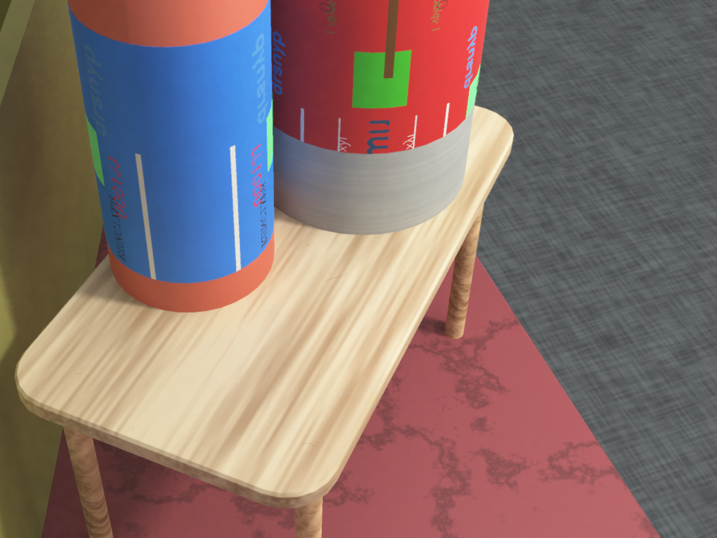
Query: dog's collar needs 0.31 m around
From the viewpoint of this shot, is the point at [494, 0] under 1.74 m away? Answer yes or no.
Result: No
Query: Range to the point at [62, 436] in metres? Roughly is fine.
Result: 0.51
